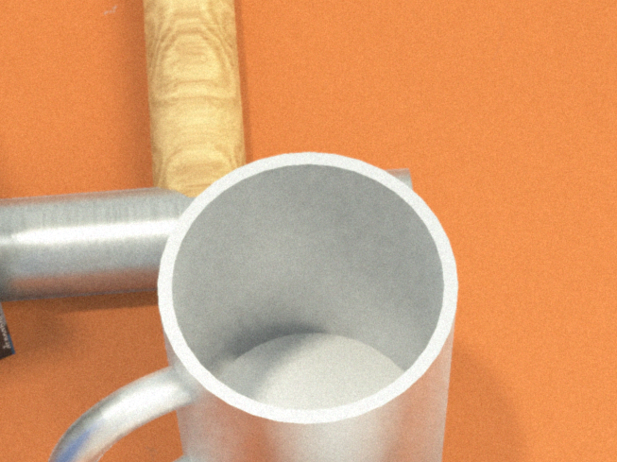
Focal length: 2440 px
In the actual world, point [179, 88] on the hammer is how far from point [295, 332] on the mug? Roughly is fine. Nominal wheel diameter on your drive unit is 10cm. approximately 7cm
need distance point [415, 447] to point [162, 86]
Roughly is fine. approximately 14cm
